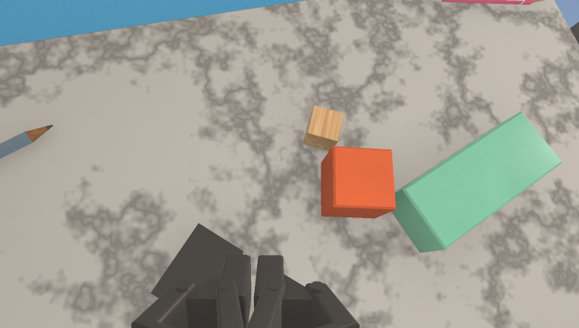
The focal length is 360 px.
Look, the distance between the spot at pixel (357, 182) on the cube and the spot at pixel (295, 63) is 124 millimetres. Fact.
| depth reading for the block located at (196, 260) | 223 millimetres |
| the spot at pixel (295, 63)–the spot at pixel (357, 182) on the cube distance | 124 millimetres |
